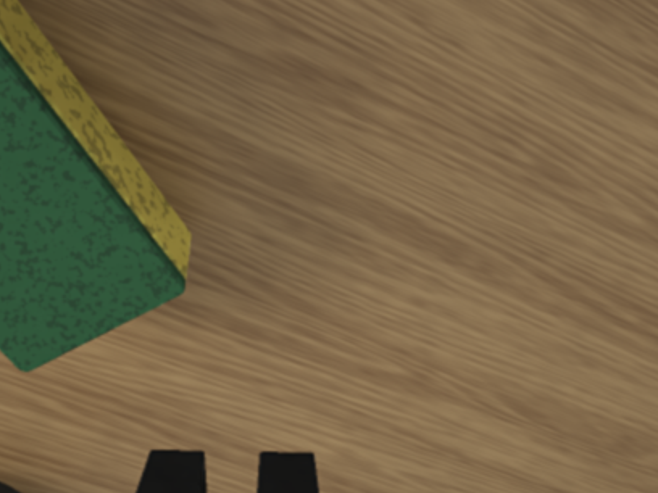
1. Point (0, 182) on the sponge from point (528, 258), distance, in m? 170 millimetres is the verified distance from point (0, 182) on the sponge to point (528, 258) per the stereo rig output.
0.17 m
